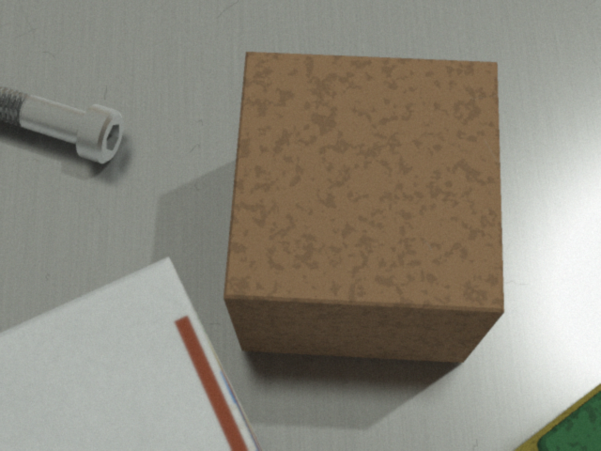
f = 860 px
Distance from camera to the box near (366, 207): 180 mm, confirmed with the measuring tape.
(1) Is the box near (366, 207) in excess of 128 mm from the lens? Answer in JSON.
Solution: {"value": true}
